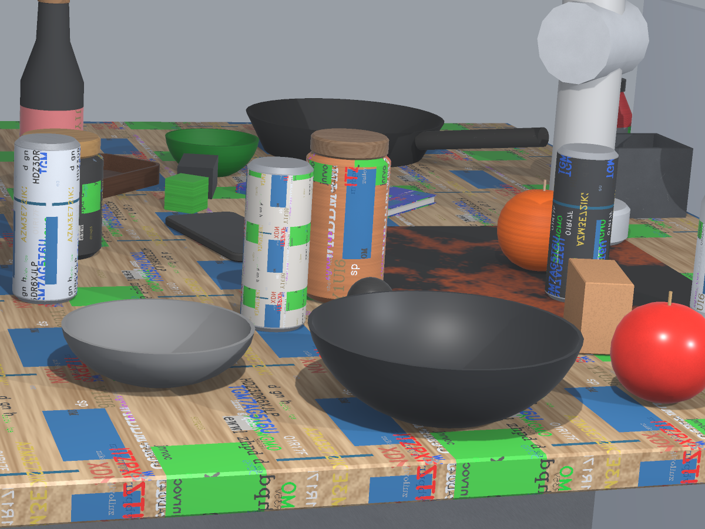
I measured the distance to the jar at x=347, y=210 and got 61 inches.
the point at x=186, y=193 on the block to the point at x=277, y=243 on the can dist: 17 inches
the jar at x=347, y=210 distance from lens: 61 inches
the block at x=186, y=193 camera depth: 74 inches
